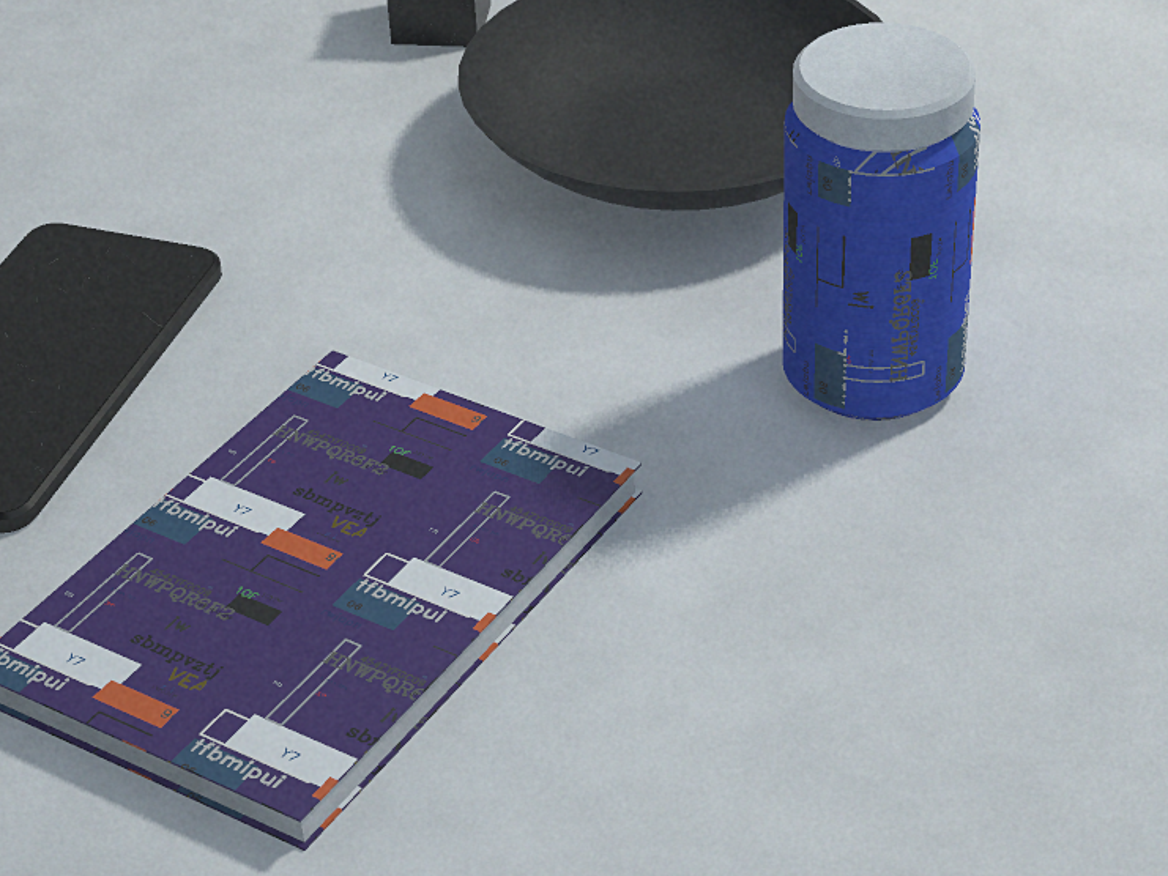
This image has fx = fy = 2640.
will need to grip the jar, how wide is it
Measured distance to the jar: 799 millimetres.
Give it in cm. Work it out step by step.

Distance from the camera ≈ 79.9 cm (your figure)
Edges: (783, 218), (972, 224)
Apparent size = √((972 − 783)² + (224 − 218)²) = 189 px
Real size = distance from the camera × apparent size / focal length = 79.9 × 189 / 2640 = 5.7 cm
